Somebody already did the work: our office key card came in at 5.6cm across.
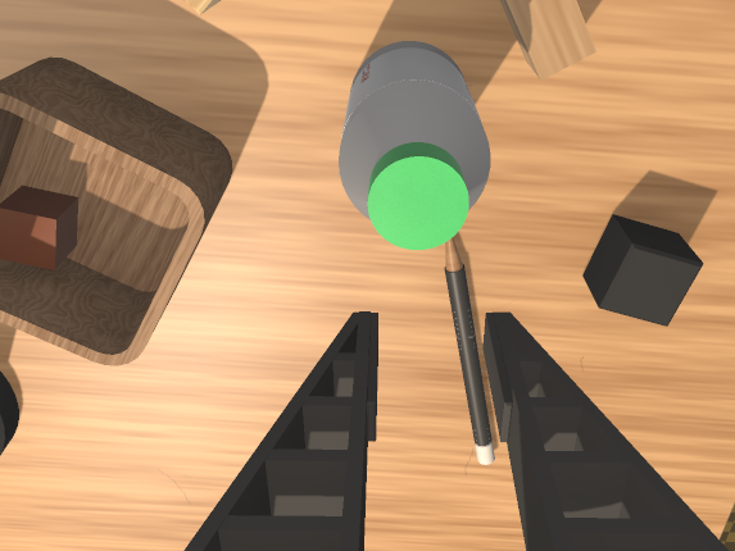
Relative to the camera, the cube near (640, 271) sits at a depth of 31.3cm.
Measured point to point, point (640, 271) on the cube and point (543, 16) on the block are 11.8cm apart.
